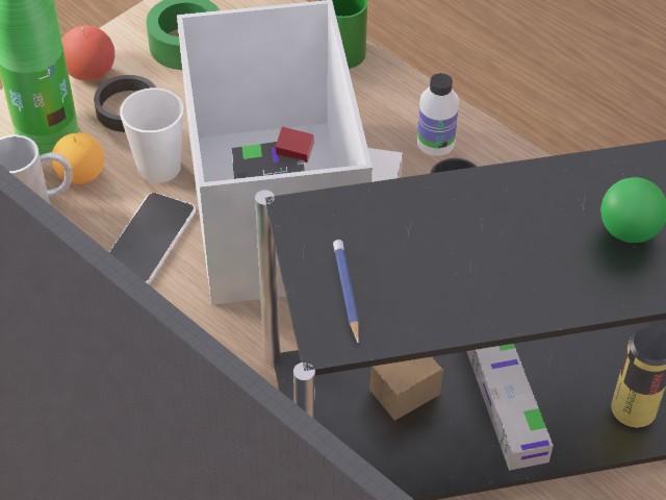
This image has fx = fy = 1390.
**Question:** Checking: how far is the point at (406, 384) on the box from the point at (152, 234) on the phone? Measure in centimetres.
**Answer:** 42.4

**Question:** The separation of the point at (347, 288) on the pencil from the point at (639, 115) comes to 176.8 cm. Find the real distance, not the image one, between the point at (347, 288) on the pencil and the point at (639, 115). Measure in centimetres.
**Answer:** 176.8

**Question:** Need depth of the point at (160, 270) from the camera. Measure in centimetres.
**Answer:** 186.3

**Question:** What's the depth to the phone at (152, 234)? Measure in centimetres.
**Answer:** 189.1

